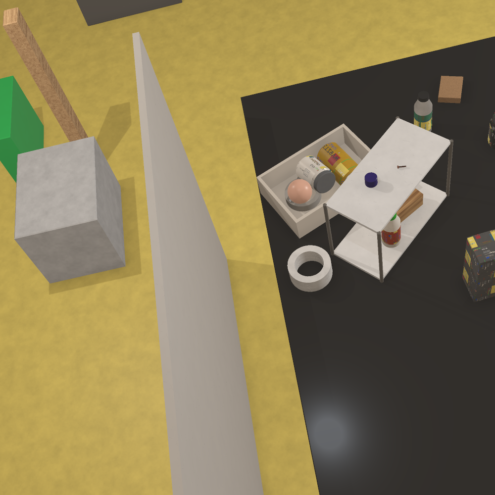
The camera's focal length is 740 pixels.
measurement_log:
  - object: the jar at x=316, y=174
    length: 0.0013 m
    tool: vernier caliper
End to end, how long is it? It looks closer to 0.11 m, so I'd double-check that 0.0013 m.
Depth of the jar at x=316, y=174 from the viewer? 2 m.
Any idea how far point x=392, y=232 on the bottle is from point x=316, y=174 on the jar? Around 0.27 m, point to point.
